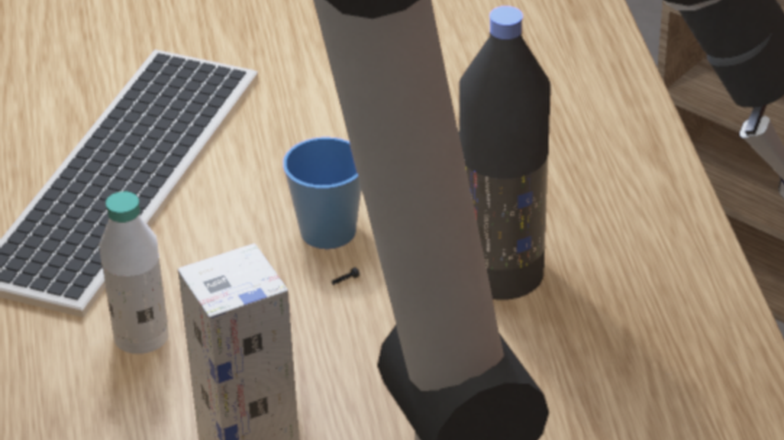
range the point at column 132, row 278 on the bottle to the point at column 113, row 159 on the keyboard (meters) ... 0.31
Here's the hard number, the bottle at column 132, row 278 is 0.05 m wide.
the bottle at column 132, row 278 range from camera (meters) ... 1.87
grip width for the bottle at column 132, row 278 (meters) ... 0.05
